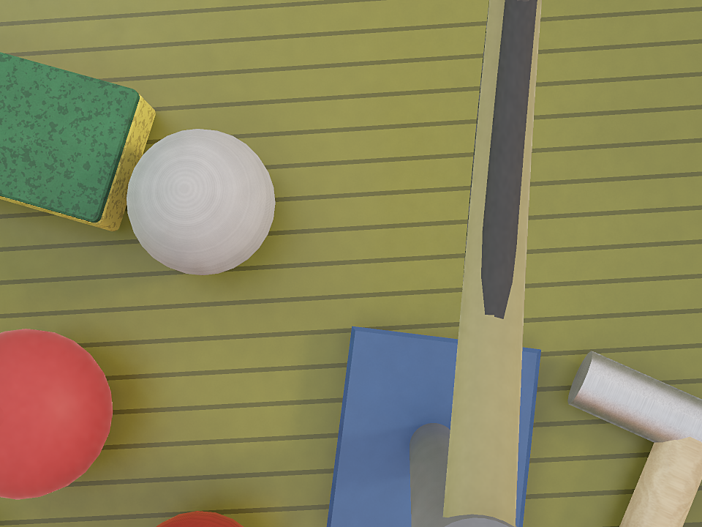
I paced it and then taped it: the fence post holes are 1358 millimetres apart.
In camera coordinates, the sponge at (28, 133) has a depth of 431 millimetres.
